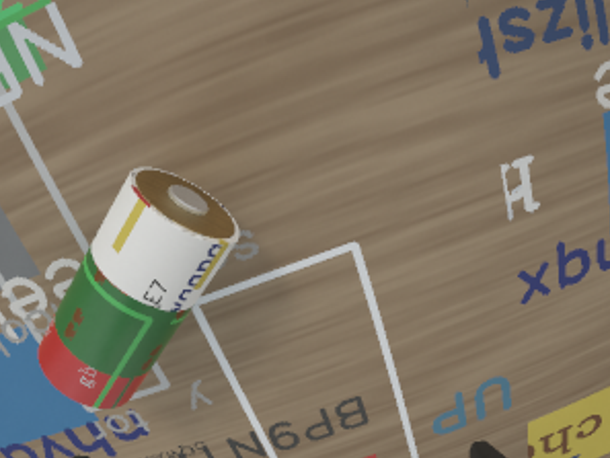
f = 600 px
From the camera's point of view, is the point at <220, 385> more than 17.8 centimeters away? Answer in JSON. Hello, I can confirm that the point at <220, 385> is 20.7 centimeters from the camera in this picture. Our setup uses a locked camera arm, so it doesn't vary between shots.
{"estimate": true}
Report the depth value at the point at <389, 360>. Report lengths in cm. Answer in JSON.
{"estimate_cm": 21.4}
